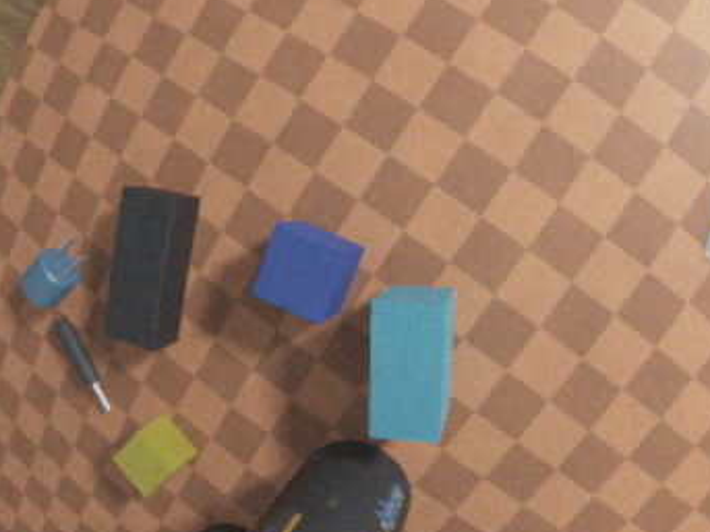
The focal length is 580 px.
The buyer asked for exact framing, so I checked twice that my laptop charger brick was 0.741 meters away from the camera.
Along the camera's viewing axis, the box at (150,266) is 0.253 meters out.
